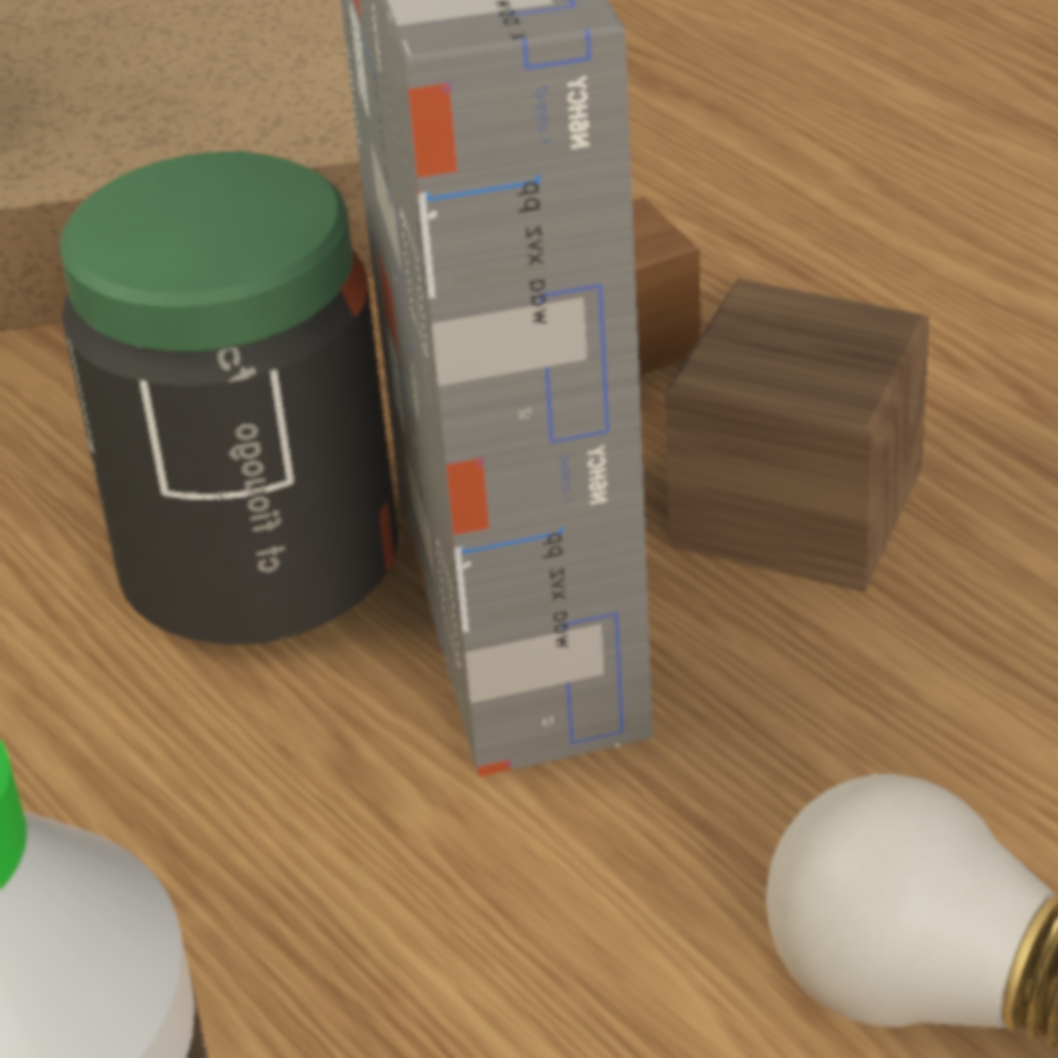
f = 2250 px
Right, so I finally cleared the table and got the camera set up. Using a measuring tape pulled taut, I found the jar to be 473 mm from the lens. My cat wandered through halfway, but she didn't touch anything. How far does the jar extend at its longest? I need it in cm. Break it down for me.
Depth ≈ 47.3 cm (given)
Edges: (183, 155), (287, 638)
Size in pixels = √((287 - 183)² + (638 - 155)²) = 494 px
Actual size = depth × size in pixels / focal length = 47.3 × 494 / 2250 = 10.4 cm
